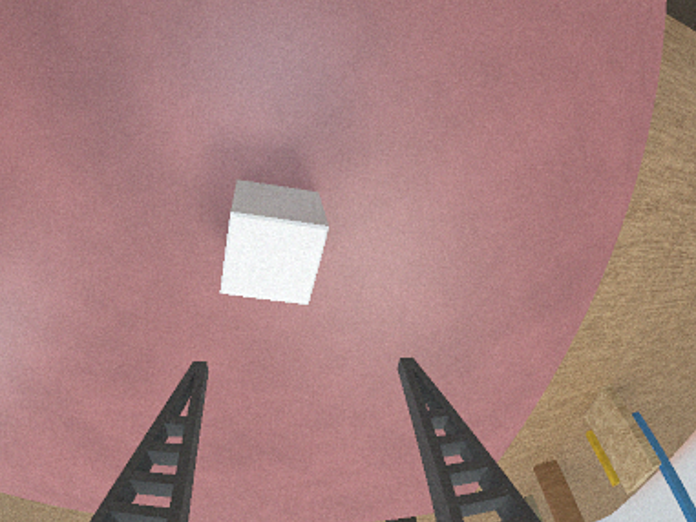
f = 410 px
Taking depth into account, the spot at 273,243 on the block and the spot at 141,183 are 6.9 cm apart.
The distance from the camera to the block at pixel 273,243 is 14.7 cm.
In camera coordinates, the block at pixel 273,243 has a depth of 14.7 cm.
